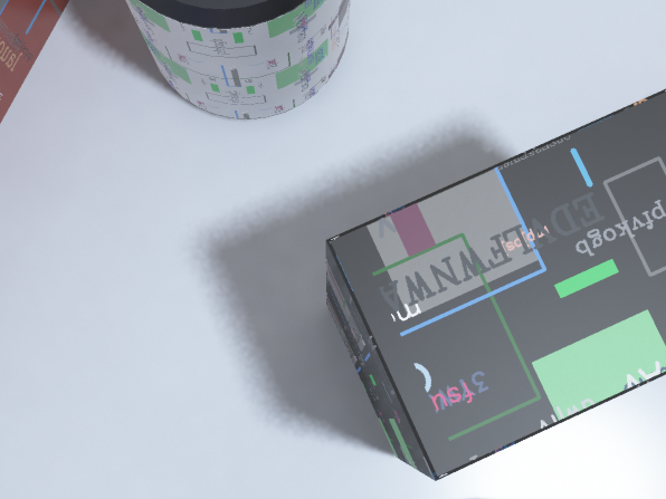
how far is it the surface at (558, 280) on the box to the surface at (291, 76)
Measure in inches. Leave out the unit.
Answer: 6
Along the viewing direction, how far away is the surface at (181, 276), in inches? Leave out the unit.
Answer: 16.7
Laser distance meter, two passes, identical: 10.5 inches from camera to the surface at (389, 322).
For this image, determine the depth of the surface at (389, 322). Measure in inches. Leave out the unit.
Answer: 10.5
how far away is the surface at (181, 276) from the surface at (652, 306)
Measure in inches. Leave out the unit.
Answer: 8
